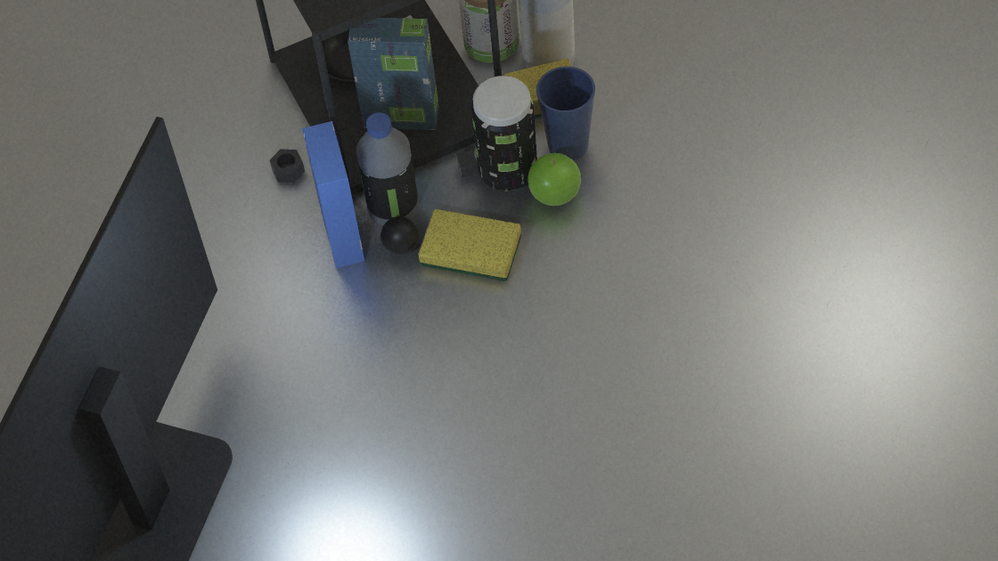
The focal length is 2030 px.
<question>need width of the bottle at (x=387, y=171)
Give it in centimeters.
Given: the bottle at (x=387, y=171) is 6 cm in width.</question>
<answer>6</answer>
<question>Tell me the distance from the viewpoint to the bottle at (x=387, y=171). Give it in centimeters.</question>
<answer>230</answer>
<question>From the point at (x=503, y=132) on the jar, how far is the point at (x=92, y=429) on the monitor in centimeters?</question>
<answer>60</answer>
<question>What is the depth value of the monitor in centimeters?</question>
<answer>203</answer>
